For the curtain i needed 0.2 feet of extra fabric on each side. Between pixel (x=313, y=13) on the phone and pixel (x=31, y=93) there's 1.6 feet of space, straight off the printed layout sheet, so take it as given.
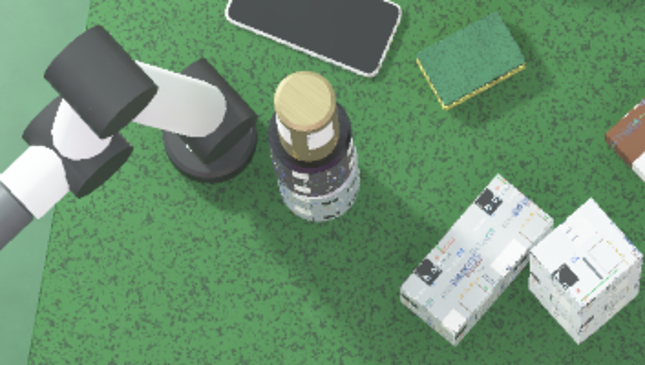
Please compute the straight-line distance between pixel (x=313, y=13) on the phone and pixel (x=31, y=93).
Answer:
1.6 feet
